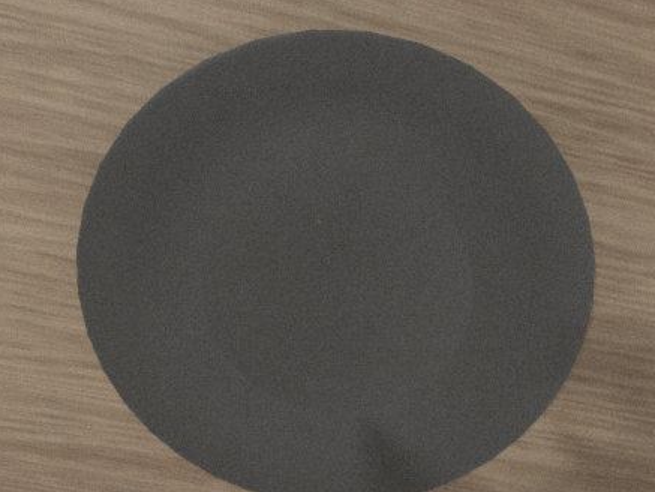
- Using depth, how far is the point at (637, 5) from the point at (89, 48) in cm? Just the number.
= 22.1
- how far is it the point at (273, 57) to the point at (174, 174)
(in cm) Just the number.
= 6.3
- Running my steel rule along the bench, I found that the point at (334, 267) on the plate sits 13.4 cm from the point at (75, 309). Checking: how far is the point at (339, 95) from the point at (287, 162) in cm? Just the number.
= 3.7
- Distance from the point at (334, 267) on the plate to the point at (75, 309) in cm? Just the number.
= 13.4
